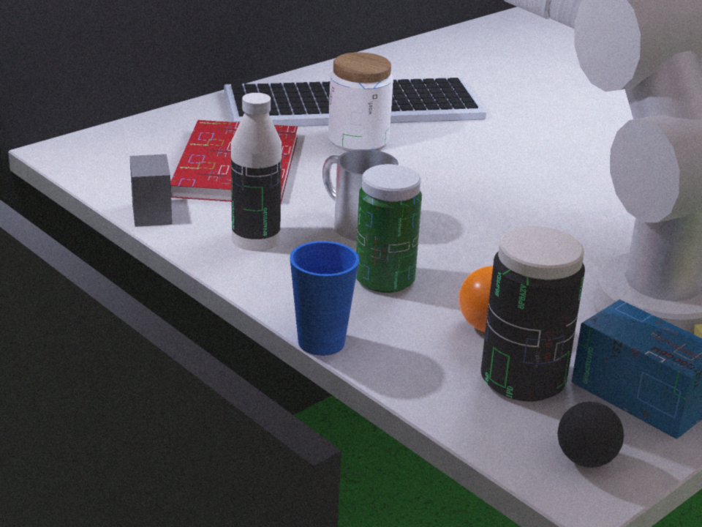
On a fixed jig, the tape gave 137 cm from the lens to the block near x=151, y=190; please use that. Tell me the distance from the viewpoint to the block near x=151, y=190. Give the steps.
Depth = 137.0 cm (as stated)
There's nothing to calculate: the depth is 137.0 cm.
